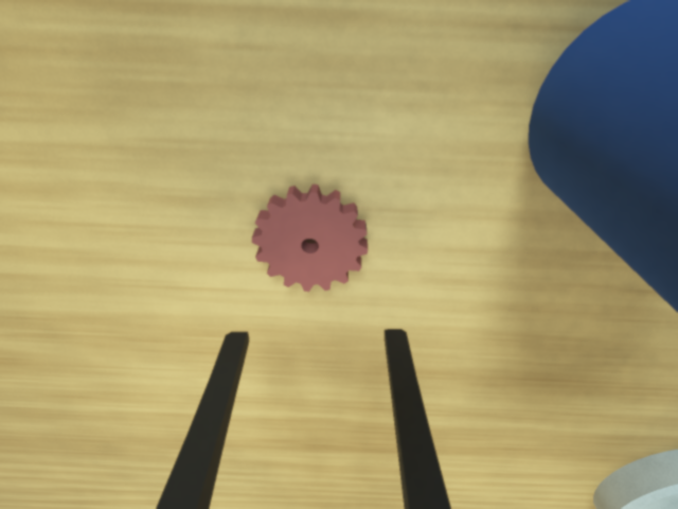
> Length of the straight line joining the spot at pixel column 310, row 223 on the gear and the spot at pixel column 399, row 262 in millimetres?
41
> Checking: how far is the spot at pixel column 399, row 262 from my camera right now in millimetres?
159
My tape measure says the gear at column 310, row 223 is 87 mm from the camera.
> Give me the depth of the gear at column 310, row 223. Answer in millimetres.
87
